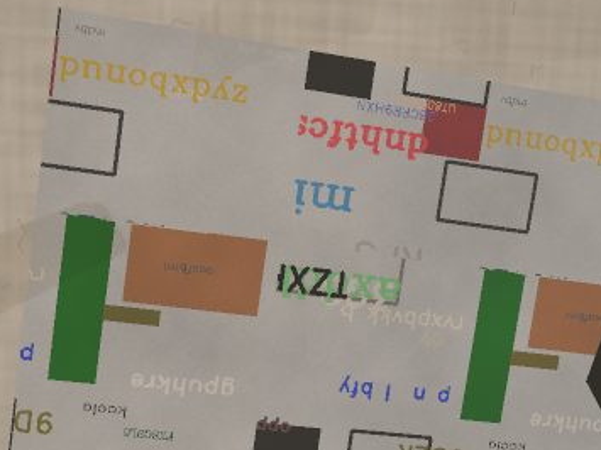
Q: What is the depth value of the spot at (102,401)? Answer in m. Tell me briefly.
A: 0.199 meters, roughly.
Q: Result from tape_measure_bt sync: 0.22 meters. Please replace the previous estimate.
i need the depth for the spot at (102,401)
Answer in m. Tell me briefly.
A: 0.22 meters.
